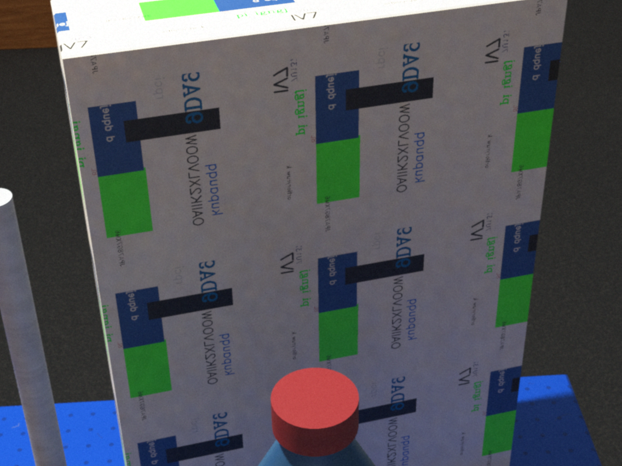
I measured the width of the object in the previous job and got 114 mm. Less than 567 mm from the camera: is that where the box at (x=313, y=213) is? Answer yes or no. Yes
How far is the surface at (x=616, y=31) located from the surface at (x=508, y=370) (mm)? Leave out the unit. 2373
